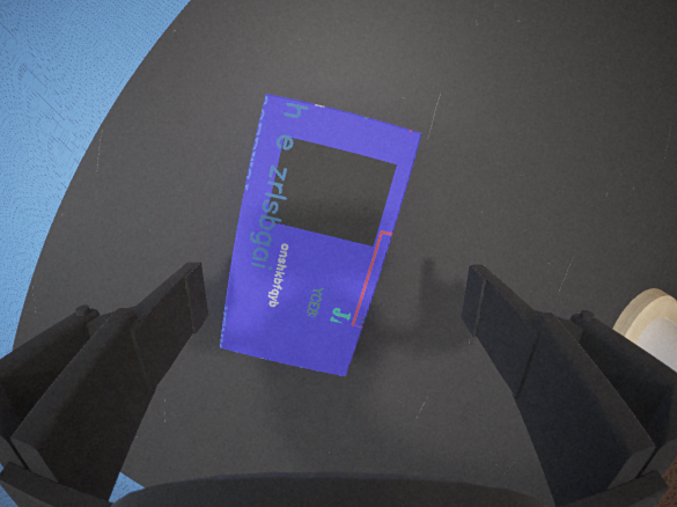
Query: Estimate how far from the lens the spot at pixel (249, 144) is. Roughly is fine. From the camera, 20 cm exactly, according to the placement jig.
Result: The spot at pixel (249, 144) sits 20 cm from the camera.
